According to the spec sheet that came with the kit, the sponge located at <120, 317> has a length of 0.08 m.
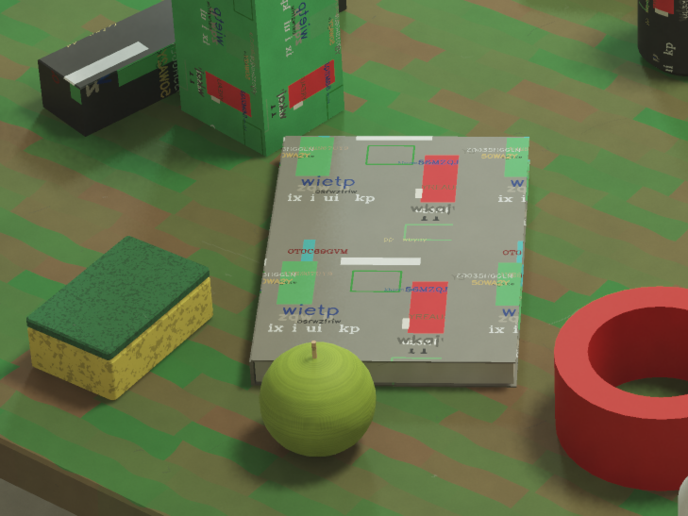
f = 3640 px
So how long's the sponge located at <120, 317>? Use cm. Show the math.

Physical size = 8.0 cm (as stated)
Answer: 8.0 cm
